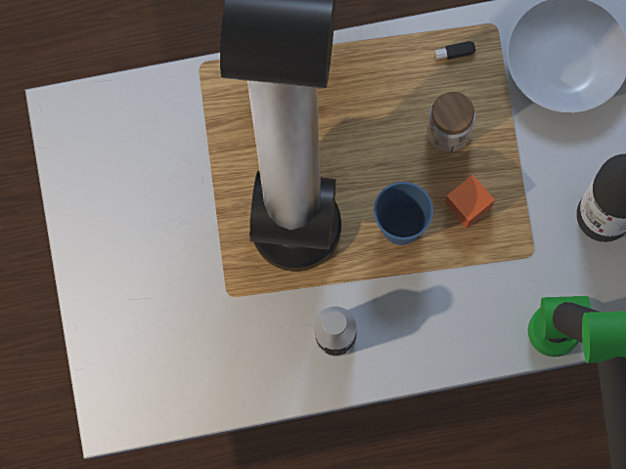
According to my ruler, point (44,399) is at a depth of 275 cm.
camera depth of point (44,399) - 275 cm
